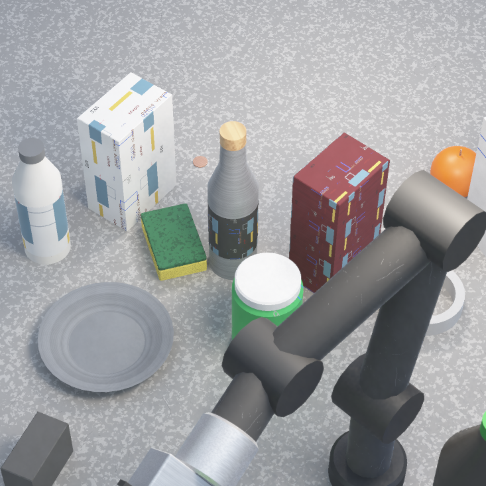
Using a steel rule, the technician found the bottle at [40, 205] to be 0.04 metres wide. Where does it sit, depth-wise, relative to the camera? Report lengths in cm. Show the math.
Real size = 4.0 cm (your figure)
Edges: (16, 205), (63, 196)
Apparent size = sqrt((63 - 16)^2 + (205 - 196)^2) = 48 px
Focal length ≈ 1360 px
Distance = focal length * real size / apparent size = 1360 * 4.0 / 48 = 113.3 cm
